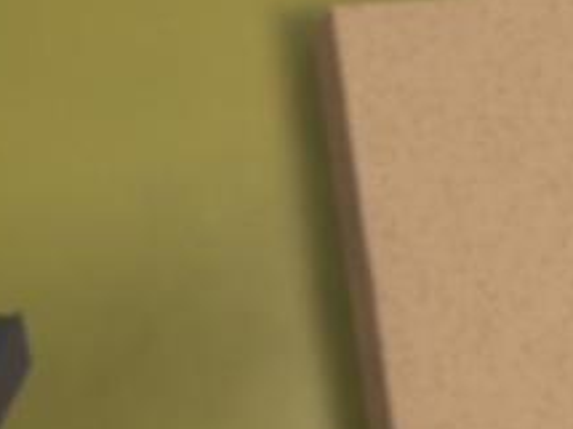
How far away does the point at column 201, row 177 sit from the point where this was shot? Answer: 21.5 cm.
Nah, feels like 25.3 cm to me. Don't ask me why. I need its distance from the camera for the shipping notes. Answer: 21.5 cm.
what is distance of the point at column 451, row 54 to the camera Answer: 19.9 cm.
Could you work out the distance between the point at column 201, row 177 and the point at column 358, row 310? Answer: 4.7 cm.
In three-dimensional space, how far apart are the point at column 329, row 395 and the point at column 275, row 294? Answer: 2.6 cm.
